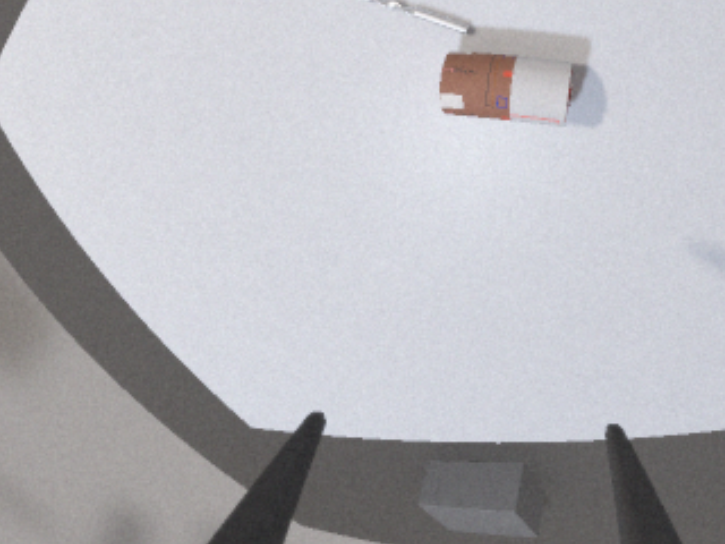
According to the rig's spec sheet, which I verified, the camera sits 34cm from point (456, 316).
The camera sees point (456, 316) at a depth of 34cm.
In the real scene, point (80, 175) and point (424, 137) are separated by 36cm, point to point.
